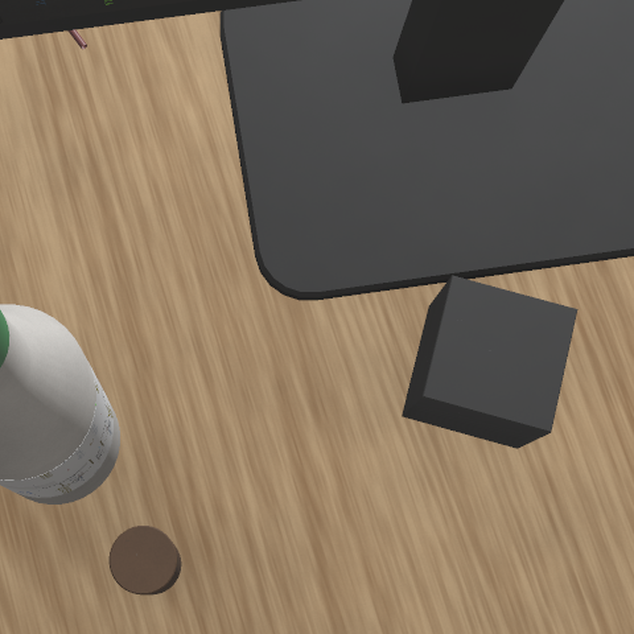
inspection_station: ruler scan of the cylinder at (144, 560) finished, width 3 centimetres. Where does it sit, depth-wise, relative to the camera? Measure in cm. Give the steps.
True size: about 3.0 cm, as given
Edges: (110, 560), (180, 560)
Size in the image = 180 - 110 = 70 px
Focal length: about 1150 px
Distance from the camera = focal length * true size / size in the image = 1150 * 3.0 / 70 = 49.3 cm
